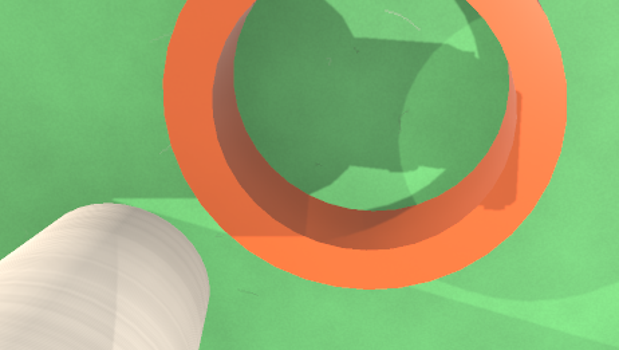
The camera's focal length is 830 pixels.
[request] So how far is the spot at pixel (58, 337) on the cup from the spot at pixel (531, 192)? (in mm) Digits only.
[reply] 117
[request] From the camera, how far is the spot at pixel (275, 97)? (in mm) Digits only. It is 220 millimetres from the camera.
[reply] 220
